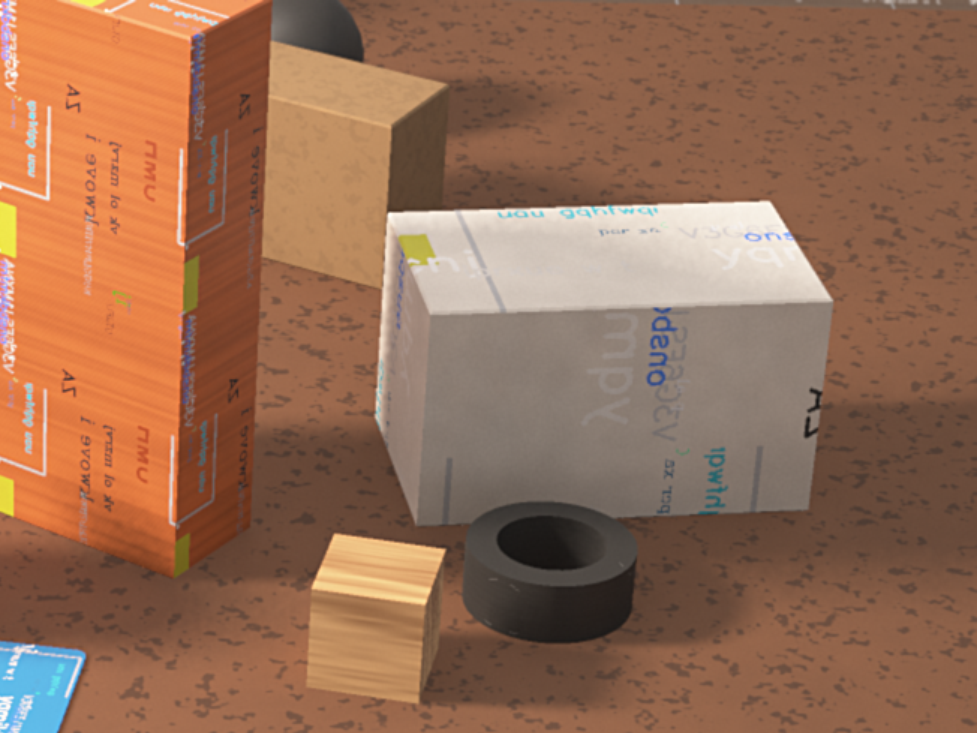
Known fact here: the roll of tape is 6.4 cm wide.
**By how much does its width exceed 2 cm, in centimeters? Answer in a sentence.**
It works out to 4.4 cm.

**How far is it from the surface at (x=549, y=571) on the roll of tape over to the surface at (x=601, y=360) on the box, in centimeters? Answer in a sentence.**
I get 9.9 cm.

